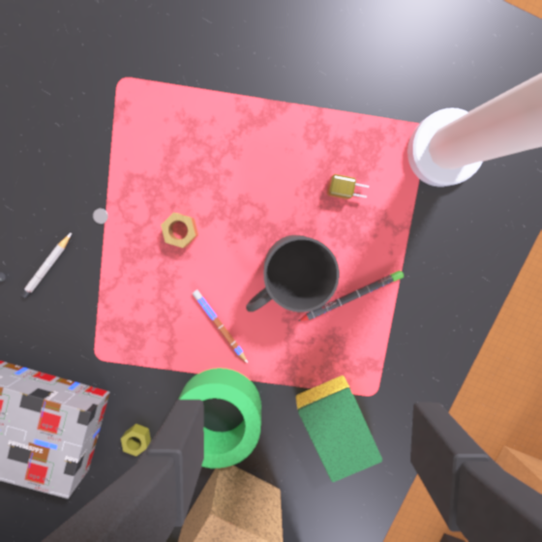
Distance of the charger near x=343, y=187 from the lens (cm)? about 43 cm
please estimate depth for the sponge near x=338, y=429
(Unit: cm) about 45.5 cm
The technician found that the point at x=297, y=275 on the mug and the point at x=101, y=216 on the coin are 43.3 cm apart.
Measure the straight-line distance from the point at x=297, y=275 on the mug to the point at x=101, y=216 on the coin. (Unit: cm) 43.3 cm
